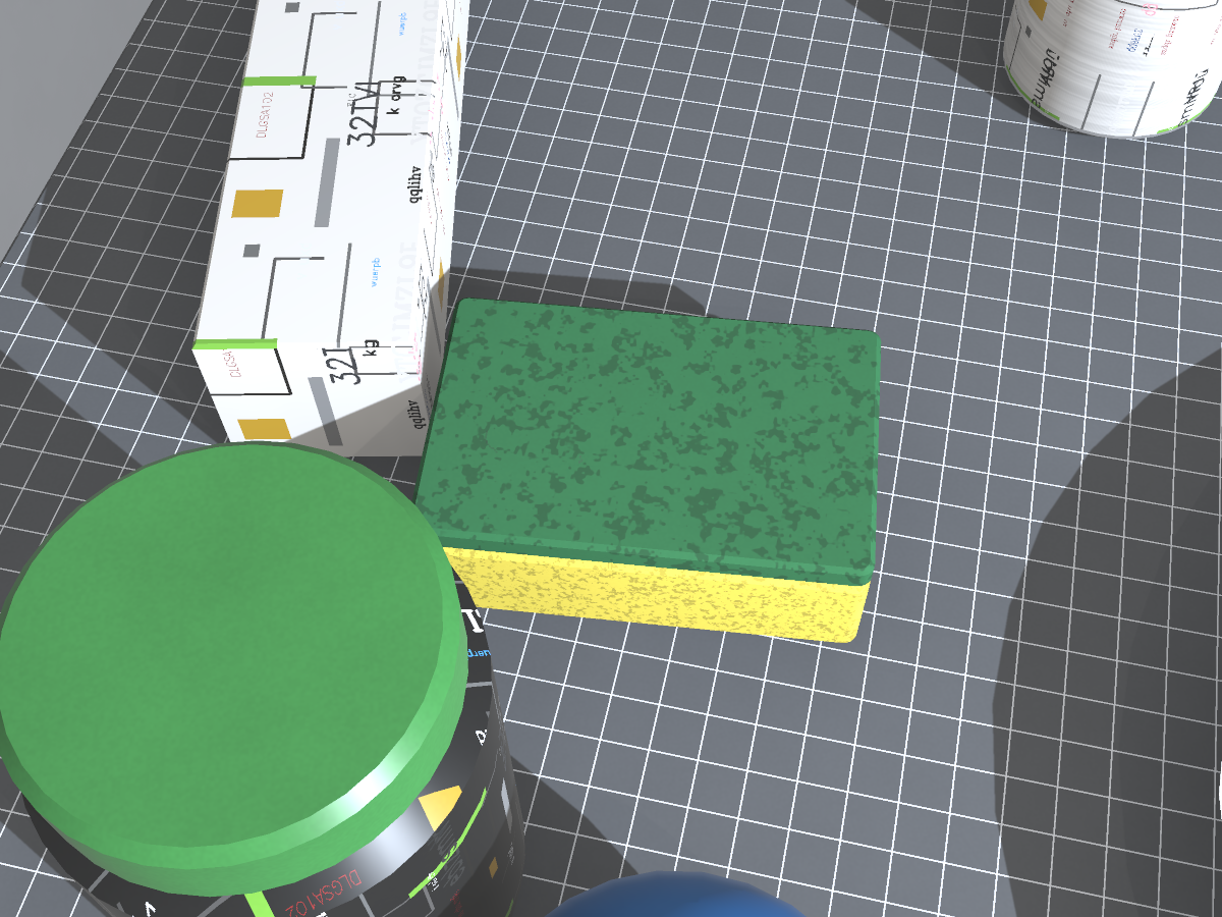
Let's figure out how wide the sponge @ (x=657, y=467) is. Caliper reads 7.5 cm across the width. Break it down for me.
True size = 7.5 cm (given)
No estimate is needed, so the answer is 7.5 cm.
